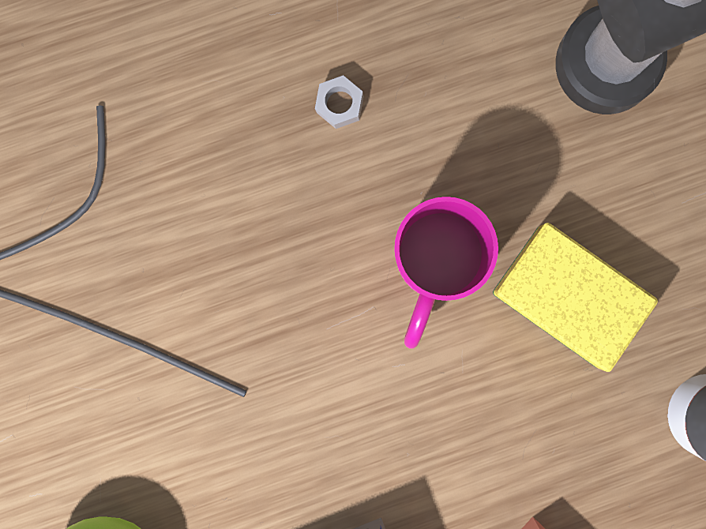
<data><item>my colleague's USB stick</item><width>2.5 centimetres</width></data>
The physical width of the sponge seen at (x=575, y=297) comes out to 6.3 centimetres.
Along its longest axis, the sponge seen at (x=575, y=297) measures 9.7 centimetres.
